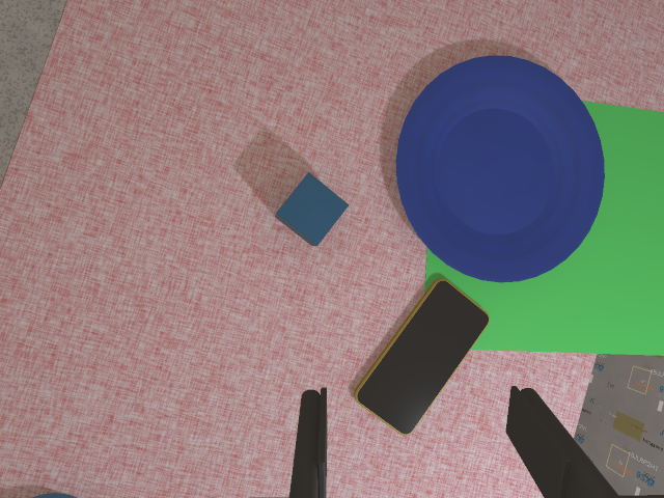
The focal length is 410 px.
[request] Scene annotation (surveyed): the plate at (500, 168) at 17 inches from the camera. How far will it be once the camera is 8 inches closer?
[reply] 9 inches.
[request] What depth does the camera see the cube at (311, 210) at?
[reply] 14.1 inches.
